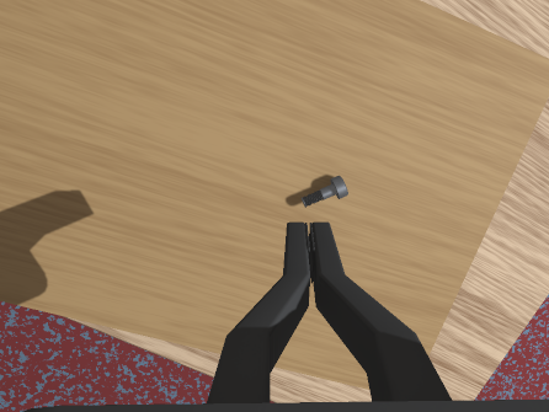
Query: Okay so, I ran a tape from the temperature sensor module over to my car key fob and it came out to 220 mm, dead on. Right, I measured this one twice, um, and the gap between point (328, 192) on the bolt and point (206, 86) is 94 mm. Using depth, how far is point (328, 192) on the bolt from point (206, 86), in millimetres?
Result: 94 mm
